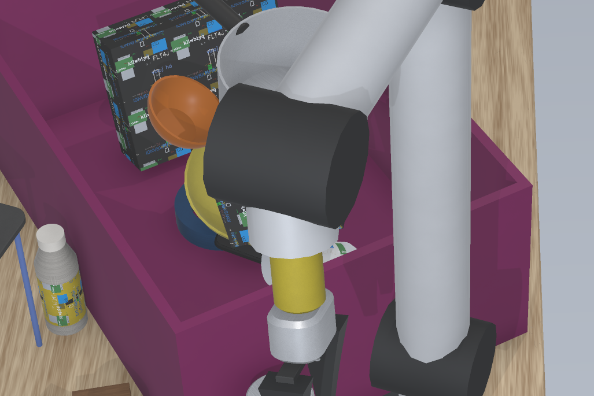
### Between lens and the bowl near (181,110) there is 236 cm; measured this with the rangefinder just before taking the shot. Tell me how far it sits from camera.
You said it's 236 cm.

